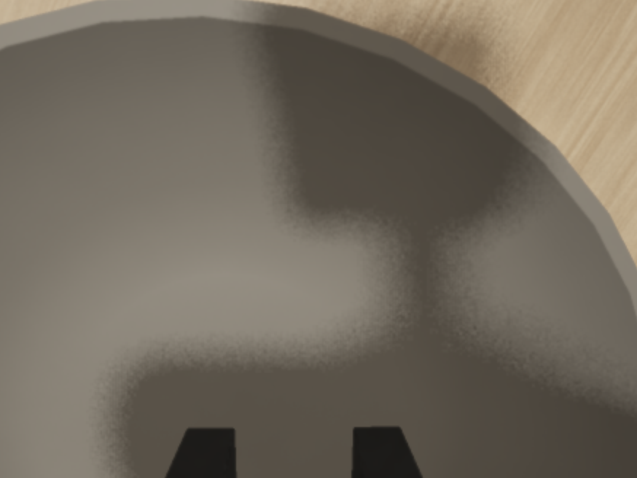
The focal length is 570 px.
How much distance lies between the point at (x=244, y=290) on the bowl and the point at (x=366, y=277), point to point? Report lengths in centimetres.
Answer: 2.8 cm.
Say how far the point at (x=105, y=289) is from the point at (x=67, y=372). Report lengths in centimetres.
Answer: 2.2 cm.
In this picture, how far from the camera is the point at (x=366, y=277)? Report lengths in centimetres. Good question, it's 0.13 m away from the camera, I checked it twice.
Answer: 13 cm.
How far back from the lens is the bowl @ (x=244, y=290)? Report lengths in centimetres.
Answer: 12.9 cm.
